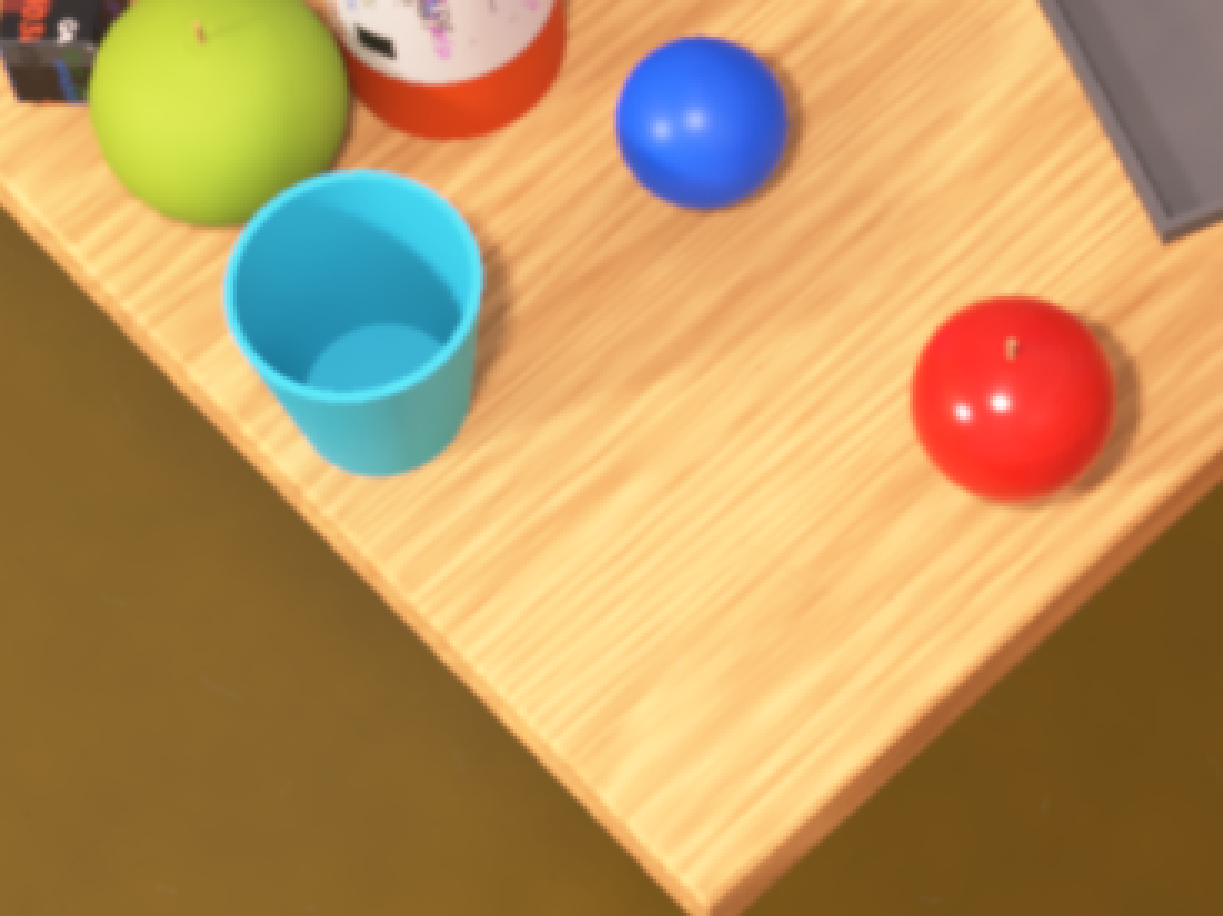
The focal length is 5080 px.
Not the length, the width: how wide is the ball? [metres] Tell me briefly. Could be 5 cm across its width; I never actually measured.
I'd estimate 0.06 metres.
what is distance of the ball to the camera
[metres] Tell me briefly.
1.63 metres, roughly.
